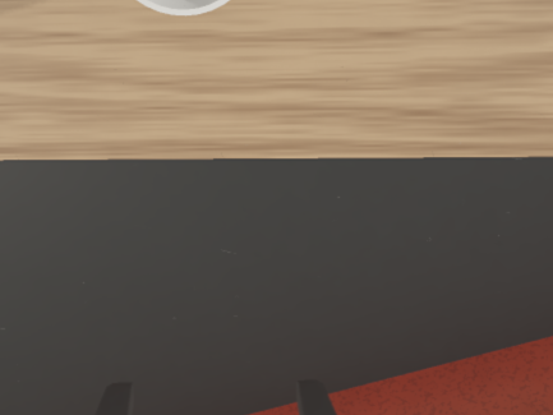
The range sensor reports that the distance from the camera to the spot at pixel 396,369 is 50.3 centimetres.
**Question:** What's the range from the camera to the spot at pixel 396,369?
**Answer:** You said it's 50.3 centimetres.

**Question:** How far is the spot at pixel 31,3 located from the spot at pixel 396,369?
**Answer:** 37.2 centimetres

